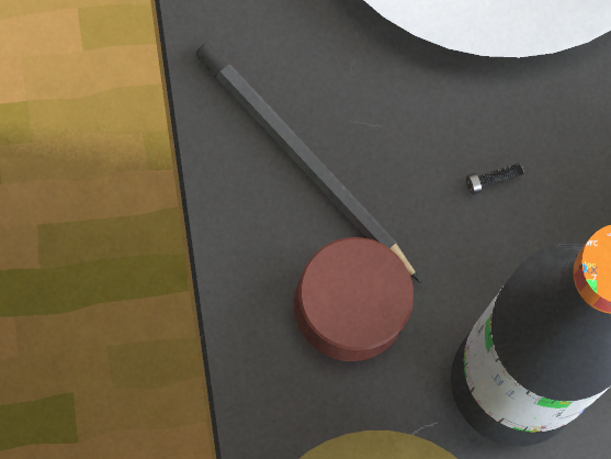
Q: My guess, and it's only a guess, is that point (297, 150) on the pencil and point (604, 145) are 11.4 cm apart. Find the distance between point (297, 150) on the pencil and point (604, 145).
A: 14.3 cm.
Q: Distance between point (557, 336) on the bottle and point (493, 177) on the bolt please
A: 19.3 cm.
